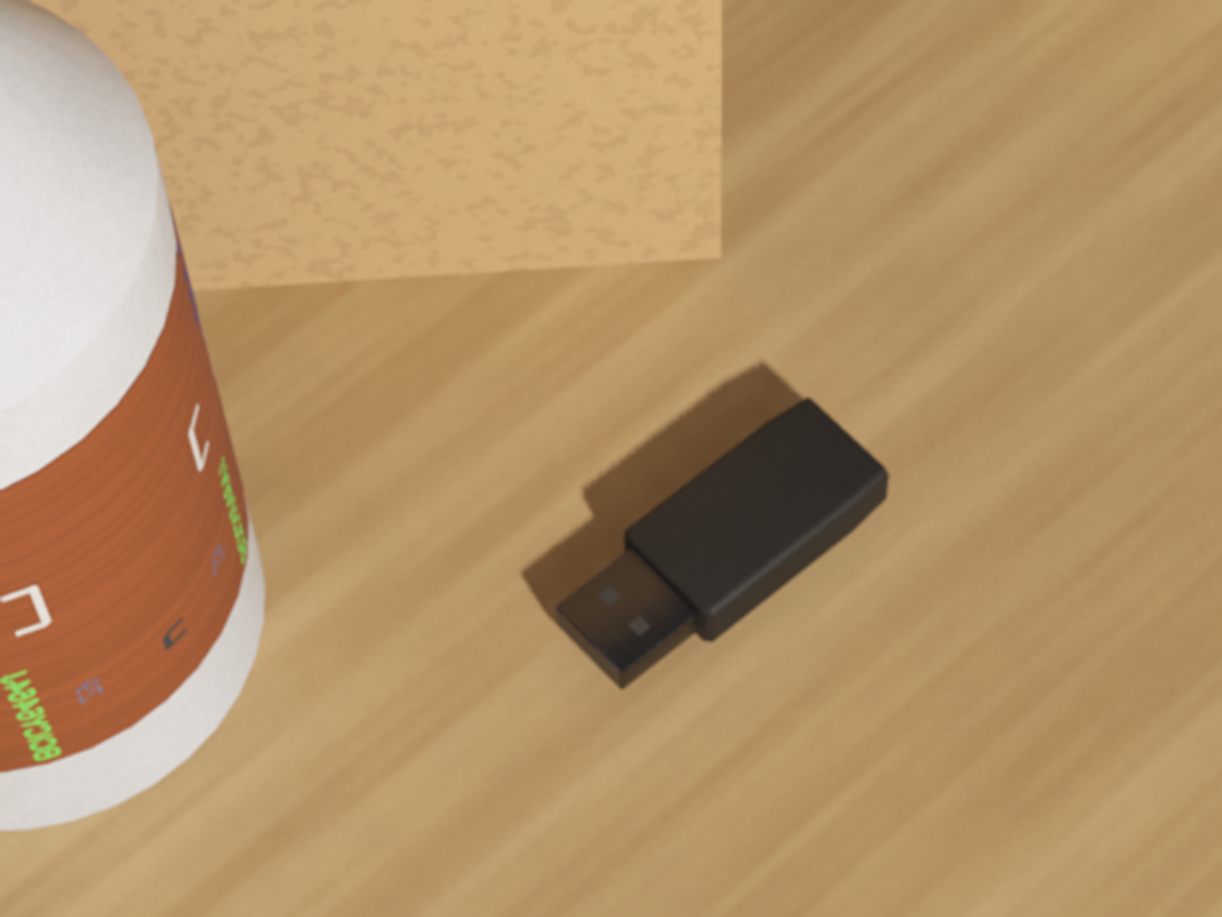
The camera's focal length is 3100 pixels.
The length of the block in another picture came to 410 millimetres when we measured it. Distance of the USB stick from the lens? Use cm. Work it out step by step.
Real span ≈ 4.2 cm
Edge pixels: (584, 652), (854, 439)
Apparent span = √((854 − 584)² + (652 − 439)²) = 344 px
Distance from the camera = focal length × real span / apparent span = 3100 × 4.2 / 344 = 37.8 cm
